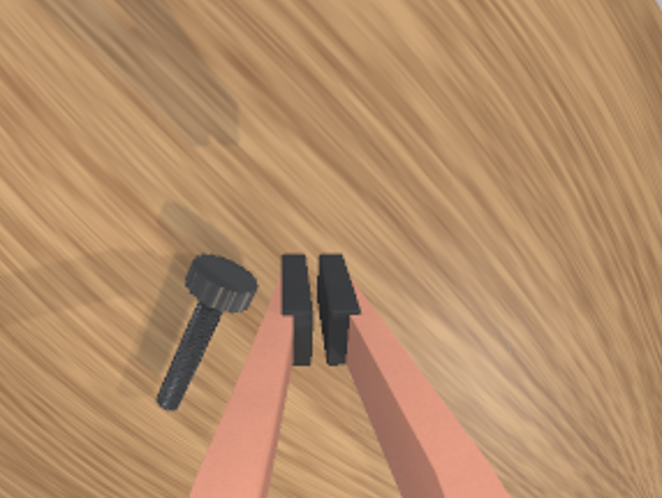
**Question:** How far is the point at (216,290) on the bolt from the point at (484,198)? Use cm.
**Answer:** That's roughly 12.4 cm.

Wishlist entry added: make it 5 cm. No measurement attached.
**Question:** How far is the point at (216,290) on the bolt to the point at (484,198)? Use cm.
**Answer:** About 12.4 cm, straight-line.

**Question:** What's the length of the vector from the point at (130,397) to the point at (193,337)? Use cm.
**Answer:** About 7.1 cm, straight-line.

